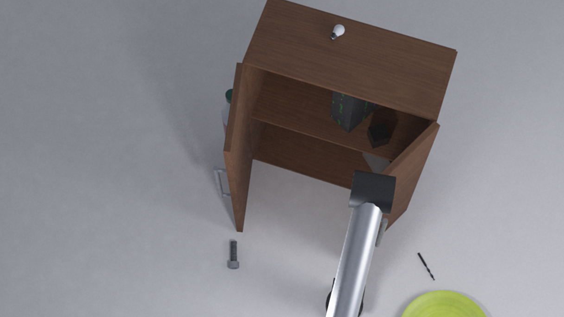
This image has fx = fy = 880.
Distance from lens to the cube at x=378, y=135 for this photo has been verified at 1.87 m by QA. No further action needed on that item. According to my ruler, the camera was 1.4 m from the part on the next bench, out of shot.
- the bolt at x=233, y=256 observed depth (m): 2.05
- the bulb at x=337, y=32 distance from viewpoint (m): 1.7
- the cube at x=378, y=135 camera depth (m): 1.87
